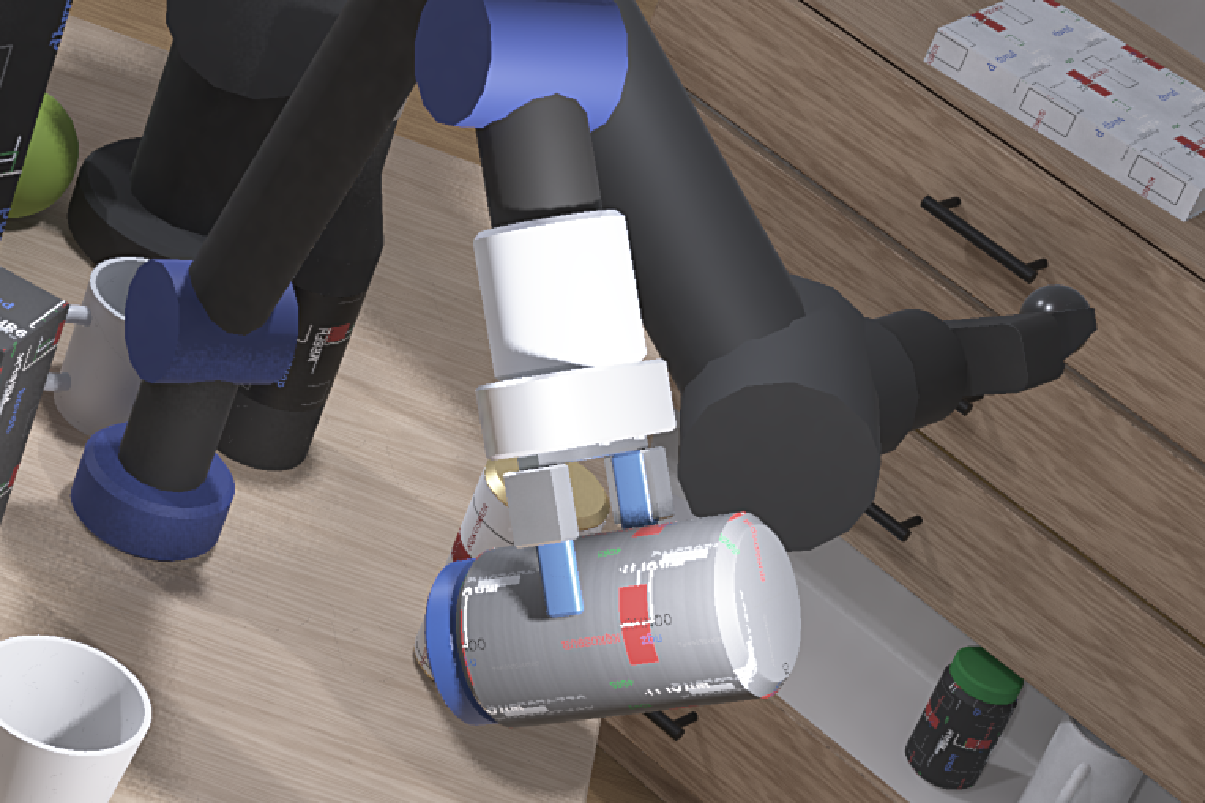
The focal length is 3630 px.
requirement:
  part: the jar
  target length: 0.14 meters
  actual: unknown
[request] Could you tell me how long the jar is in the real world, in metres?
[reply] About 0.16 meters.
